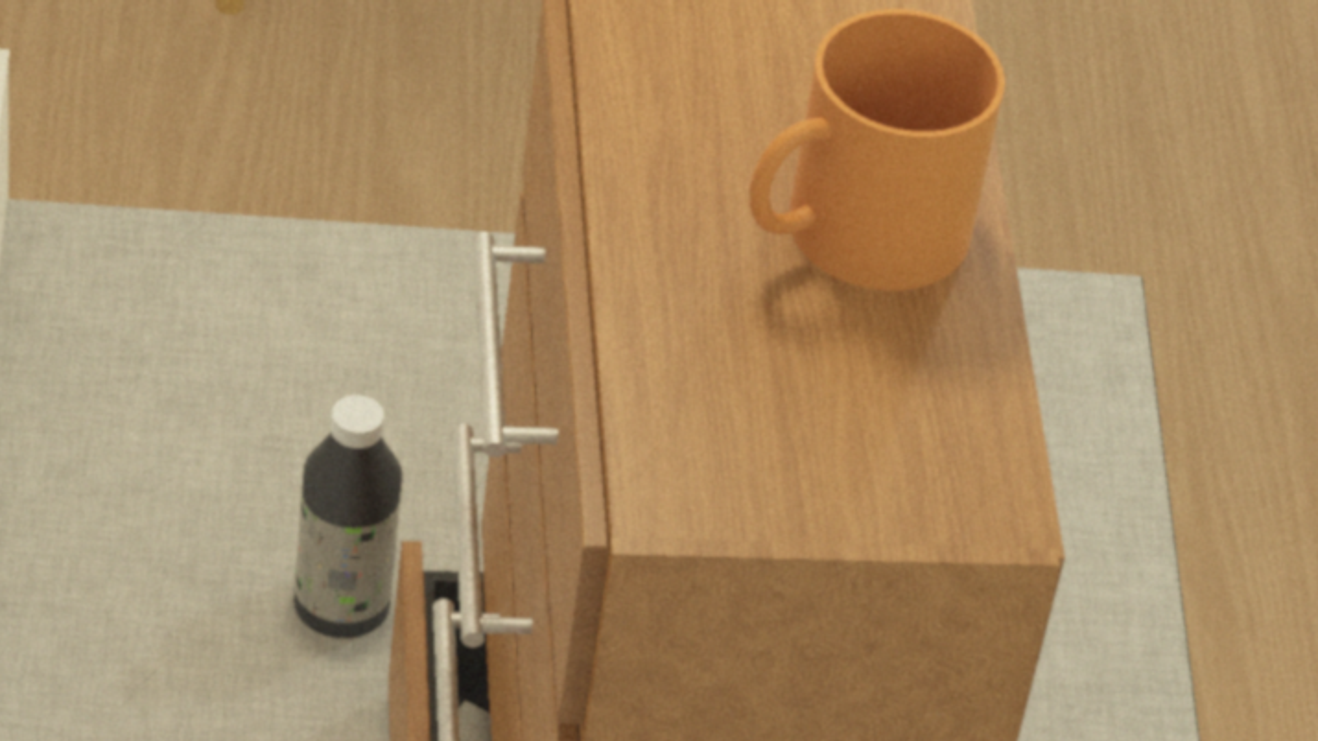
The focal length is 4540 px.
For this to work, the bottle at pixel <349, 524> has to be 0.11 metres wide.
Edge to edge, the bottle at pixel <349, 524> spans 0.06 metres.
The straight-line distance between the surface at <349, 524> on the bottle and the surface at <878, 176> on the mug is 0.63 metres.
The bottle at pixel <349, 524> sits 2.67 metres from the camera.
